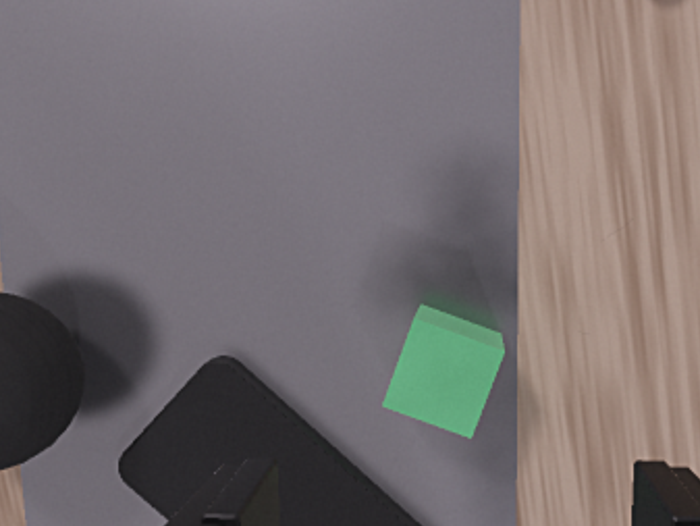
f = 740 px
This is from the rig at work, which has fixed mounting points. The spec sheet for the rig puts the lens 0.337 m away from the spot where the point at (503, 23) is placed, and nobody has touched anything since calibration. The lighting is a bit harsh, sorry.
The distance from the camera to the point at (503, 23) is 0.337 m.
